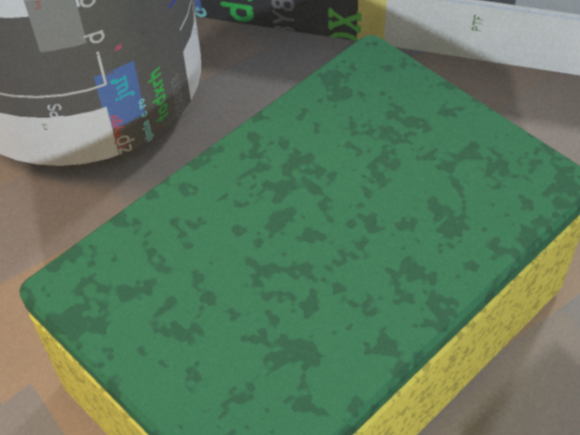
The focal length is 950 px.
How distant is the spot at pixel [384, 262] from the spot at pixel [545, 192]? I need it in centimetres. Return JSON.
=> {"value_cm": 3.6}
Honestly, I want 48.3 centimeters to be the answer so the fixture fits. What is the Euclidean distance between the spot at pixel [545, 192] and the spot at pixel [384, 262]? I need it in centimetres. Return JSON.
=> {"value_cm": 3.6}
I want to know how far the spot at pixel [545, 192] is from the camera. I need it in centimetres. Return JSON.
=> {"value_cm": 18.2}
